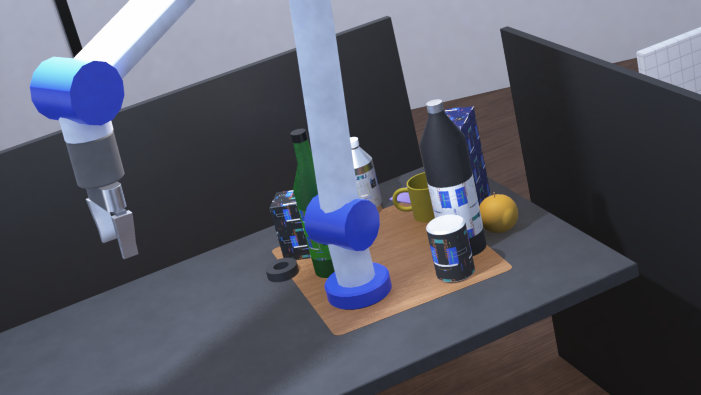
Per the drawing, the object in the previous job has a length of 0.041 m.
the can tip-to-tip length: 0.13 m
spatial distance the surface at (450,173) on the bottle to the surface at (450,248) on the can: 0.14 m
